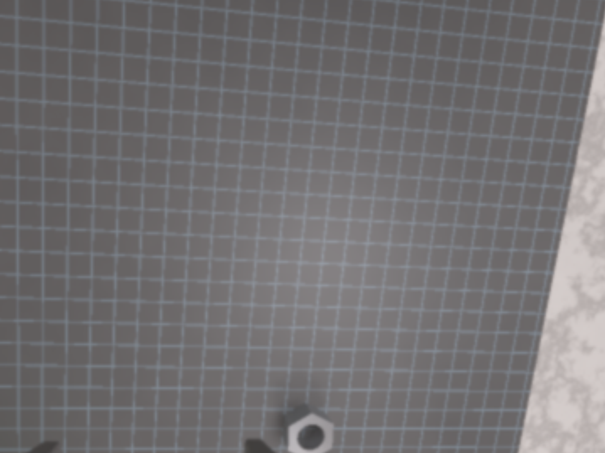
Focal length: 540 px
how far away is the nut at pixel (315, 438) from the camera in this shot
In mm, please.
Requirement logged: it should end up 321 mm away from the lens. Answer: 389
